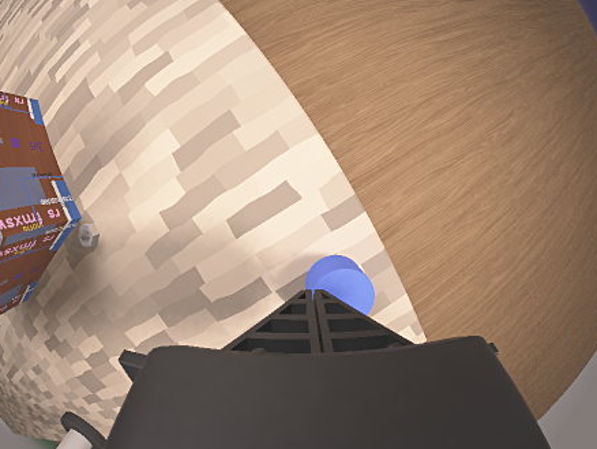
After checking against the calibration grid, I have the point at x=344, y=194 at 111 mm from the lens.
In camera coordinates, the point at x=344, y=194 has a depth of 111 mm.
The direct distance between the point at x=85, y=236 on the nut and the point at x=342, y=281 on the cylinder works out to 140 mm.
